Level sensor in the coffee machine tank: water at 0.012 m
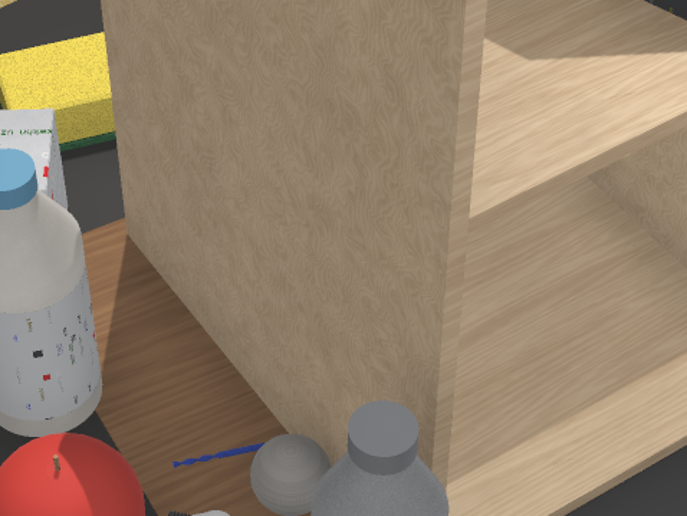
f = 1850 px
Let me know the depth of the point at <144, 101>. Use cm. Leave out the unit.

99

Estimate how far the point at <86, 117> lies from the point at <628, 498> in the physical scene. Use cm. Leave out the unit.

41.2

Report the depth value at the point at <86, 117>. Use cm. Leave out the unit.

115.1

